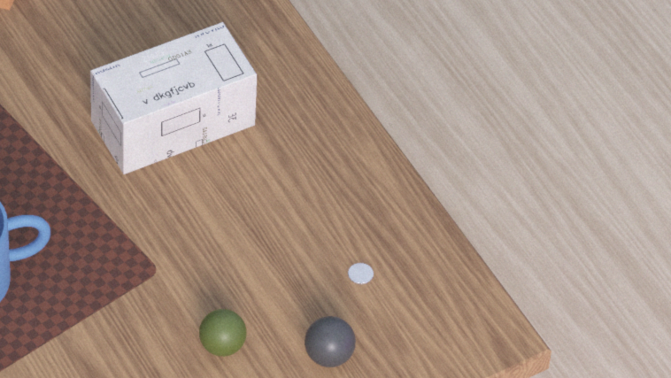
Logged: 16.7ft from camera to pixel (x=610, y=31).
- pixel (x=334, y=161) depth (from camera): 12.1ft
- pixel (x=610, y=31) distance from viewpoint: 16.7ft
